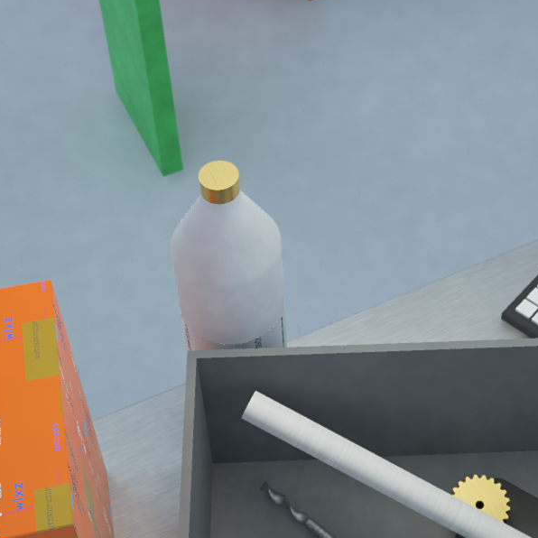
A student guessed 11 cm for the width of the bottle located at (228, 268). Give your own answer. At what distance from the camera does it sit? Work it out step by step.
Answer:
Actual size ≈ 8.5 cm
Edge pixels: (172, 258), (281, 252)
Size in the image = √((281 − 172)² + (258 − 252)²) = 109 px
Focal length ≈ 1200 px
Depth = focal length × actual size / size in the image = 1200 × 8.5 / 109 = 93.6 cm
